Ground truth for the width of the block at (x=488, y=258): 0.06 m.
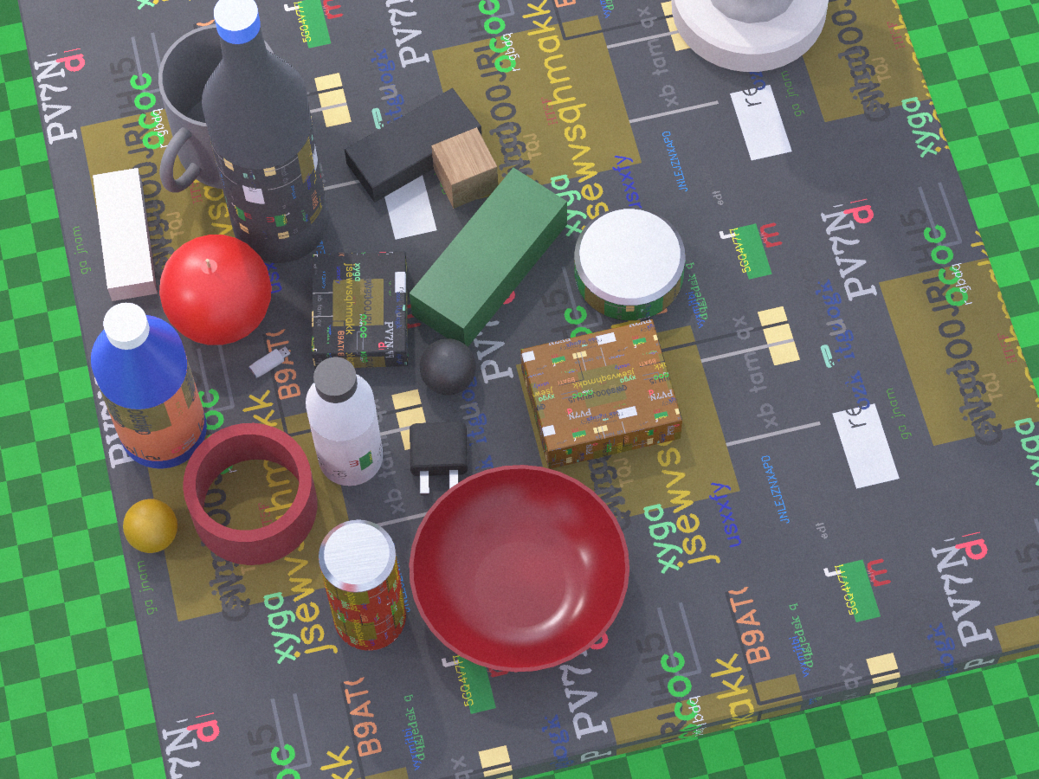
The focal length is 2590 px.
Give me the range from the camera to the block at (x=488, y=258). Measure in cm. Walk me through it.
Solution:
True size: about 6.0 cm (as stated)
Opposite edges: (459, 233), (520, 282)
Size in pixels = sqrt((520 - 459)^2 + (282 - 233)^2) = 78 px
Depth = focal length * true size / size in pixels = 2590 * 6.0 / 78 = 199.2 cm
